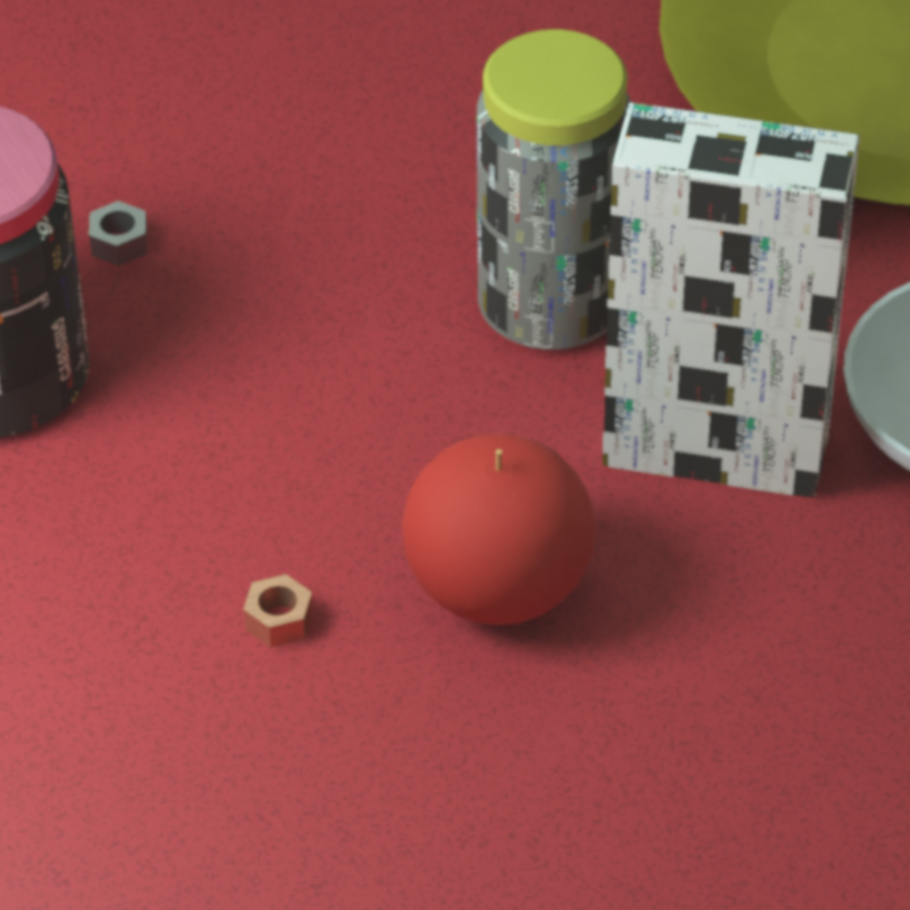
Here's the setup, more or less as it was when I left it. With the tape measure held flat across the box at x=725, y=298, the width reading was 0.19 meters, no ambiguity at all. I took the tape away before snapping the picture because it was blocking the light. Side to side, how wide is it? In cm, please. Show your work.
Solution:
Actual size = 19.0 cm (your figure)
So the width is 19.0 cm.
